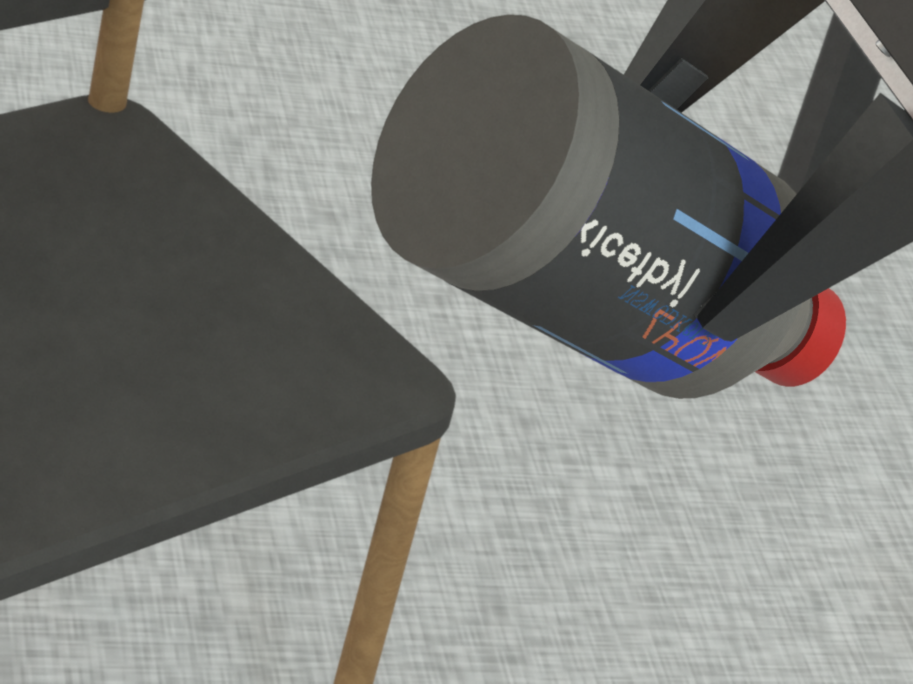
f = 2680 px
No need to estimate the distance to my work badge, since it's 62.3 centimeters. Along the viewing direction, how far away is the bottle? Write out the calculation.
Actual size ~ 6.3 cm
Opposite edges: (546, 334), (687, 117)
Size in the image = sqrt((687 - 546)**2 + (334 - 117)**2) = 259 px
Distance = focal length * actual size / size in the image = 2680 * 6.3 / 259 = 65.2 cm
